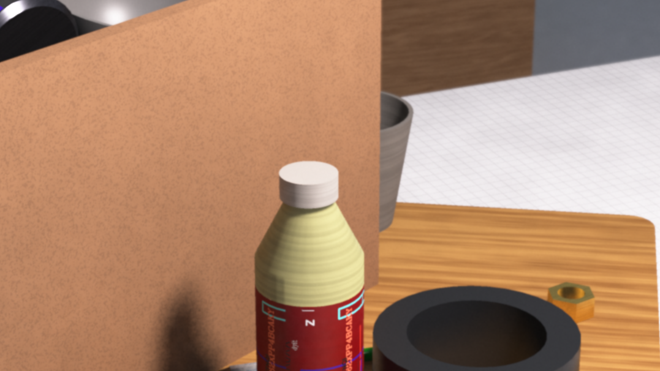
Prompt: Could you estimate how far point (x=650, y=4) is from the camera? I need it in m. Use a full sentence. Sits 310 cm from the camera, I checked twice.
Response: The depth of point (x=650, y=4) is 3.1 m.

